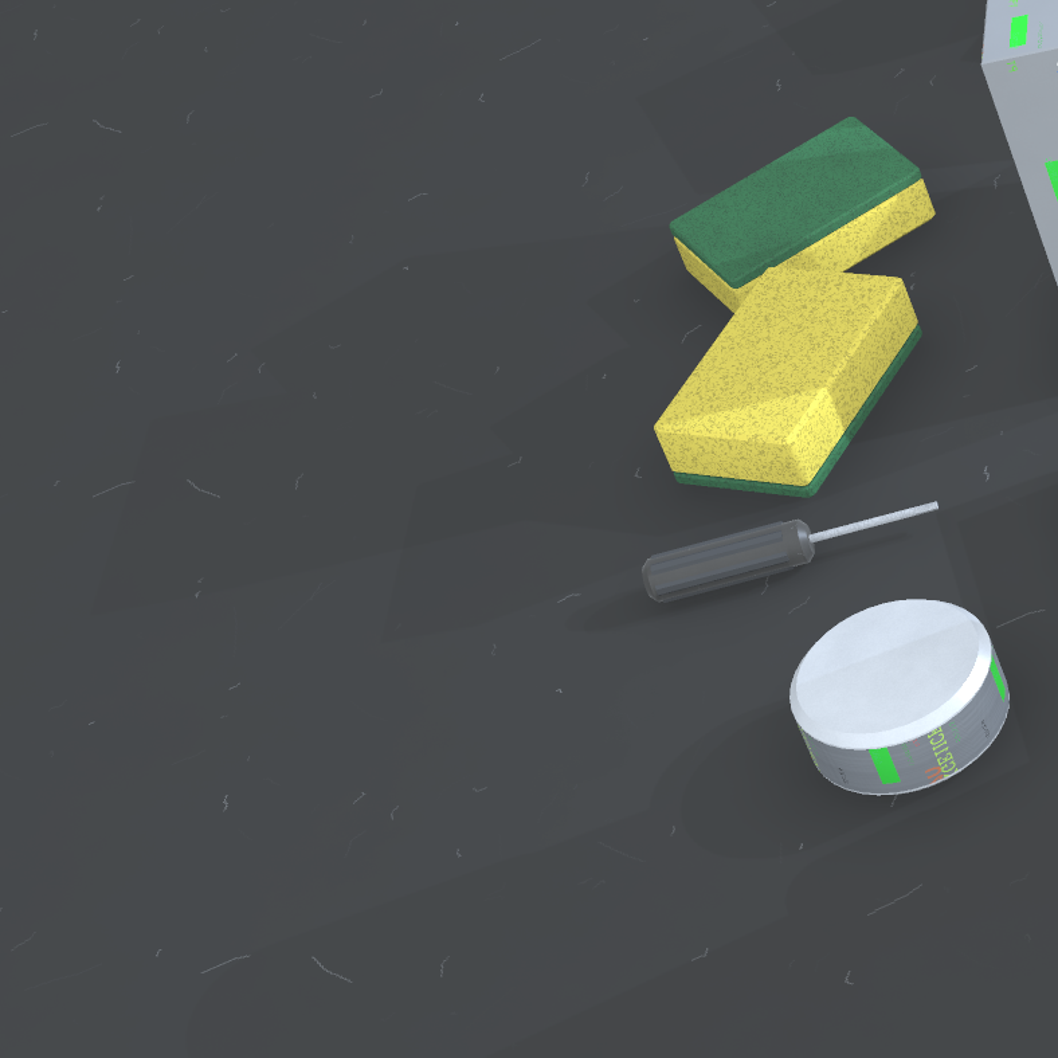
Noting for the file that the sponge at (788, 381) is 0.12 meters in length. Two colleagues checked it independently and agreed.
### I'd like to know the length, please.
0.12 meters

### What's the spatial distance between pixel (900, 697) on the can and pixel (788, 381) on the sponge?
around 0.23 meters

